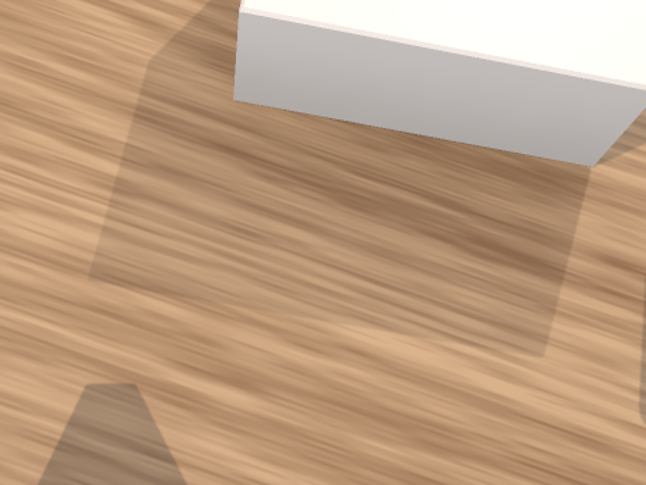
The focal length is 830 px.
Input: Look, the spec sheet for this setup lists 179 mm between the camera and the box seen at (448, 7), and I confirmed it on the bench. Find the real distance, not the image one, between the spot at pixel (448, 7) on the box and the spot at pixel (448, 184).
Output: 44 mm.
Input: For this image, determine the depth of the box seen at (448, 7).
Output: 179 mm.
